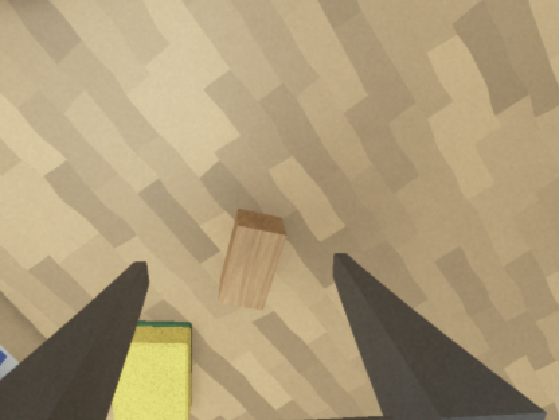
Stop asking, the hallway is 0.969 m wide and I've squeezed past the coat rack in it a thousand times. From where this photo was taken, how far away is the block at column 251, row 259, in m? Looks like 0.255 m.
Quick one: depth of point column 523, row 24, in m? 0.234 m, roughly.
